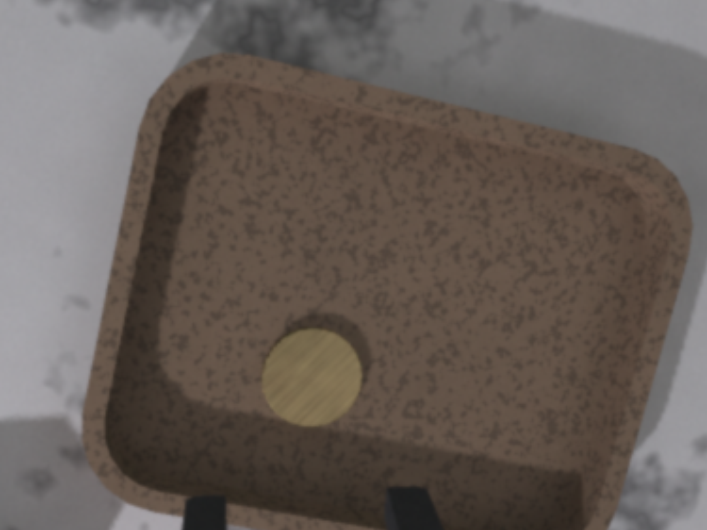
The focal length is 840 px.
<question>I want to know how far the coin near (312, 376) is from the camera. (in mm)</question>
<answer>179</answer>
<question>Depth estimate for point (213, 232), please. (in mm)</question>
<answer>174</answer>
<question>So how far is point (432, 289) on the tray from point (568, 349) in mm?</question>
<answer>34</answer>
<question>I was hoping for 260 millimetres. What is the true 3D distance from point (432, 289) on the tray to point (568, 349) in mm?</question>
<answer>34</answer>
